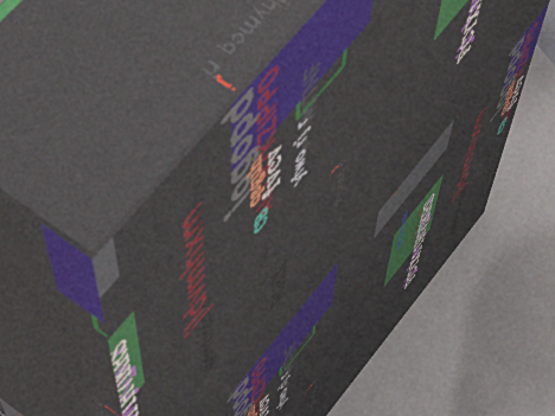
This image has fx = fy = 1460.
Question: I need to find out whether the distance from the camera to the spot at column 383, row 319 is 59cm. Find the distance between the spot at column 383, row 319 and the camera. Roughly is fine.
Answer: Approximately 53cm.

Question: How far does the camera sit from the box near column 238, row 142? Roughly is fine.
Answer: Approximately 28cm.

